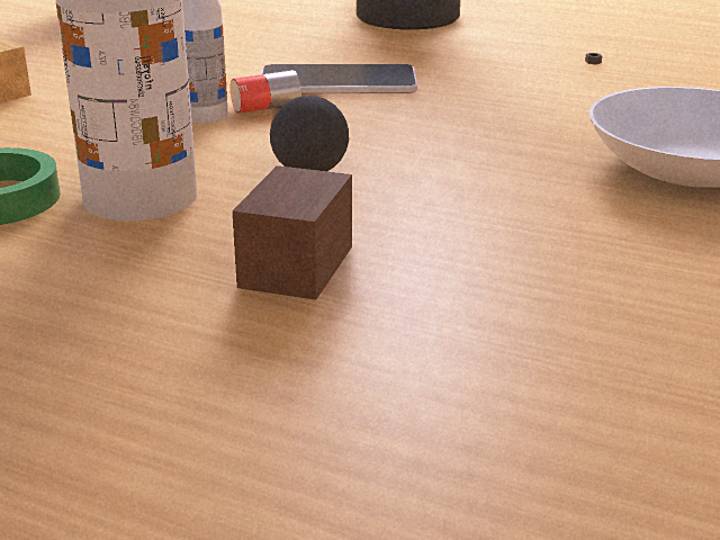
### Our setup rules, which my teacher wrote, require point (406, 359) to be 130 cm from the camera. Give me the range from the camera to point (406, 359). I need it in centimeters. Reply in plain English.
Point (406, 359) sits 60 cm from the camera.

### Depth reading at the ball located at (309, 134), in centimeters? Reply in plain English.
The distance between the lens and the ball located at (309, 134) is 80 cm.

